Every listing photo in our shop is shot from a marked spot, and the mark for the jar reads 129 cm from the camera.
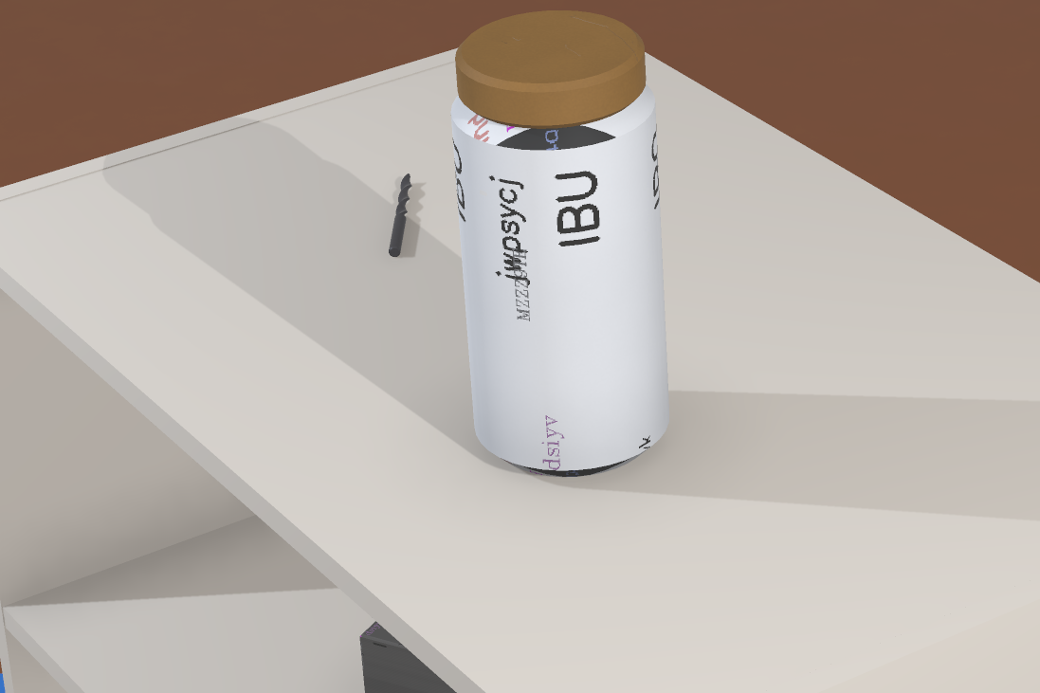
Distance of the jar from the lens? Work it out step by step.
Depth ≈ 129.0 cm (from the question)
Answer: 129.0 cm
